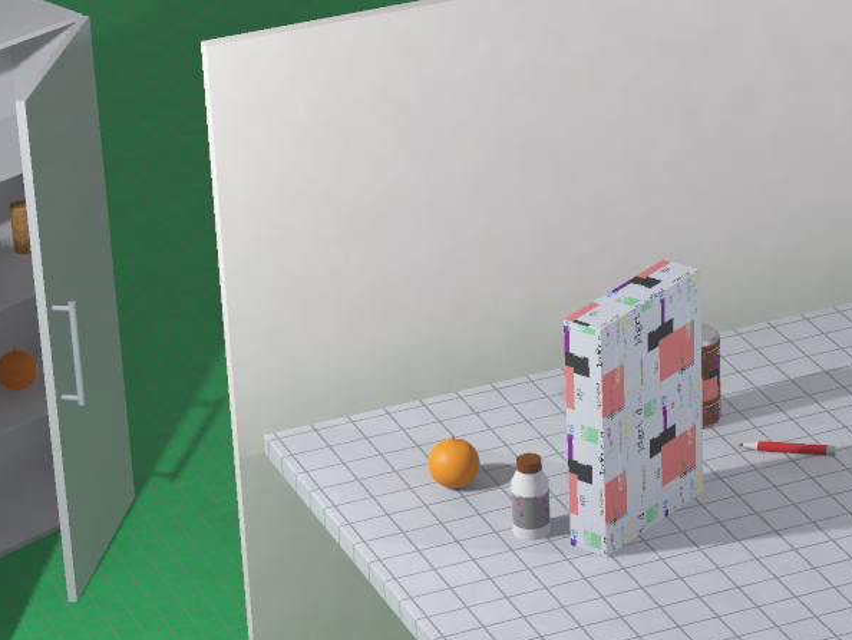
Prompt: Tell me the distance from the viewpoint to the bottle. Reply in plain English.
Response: It's about 4.37 meters away.

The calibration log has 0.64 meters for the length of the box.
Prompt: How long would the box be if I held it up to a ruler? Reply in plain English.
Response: That's given as 0.64 meters.

